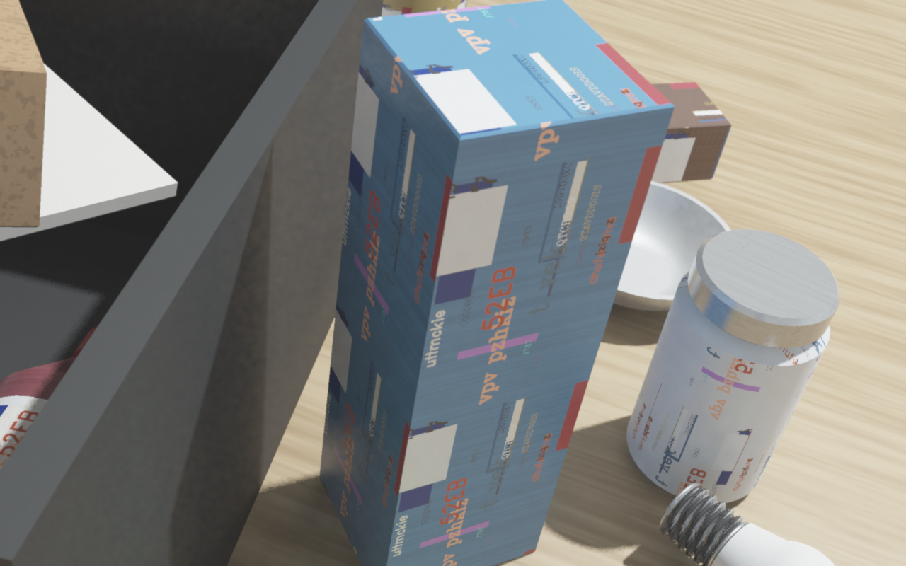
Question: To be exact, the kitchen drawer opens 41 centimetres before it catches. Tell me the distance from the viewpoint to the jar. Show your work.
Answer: Real size ≈ 5.8 cm
Edge pixels: (661, 332), (799, 400)
Size in pixels = √((799 − 661)² + (400 − 332)²) = 154 px
Focal length ≈ 1120 px
Distance from the camera = focal length × real size ÷ size in pixels = 1120 × 5.8 ÷ 154 = 42.2 cm
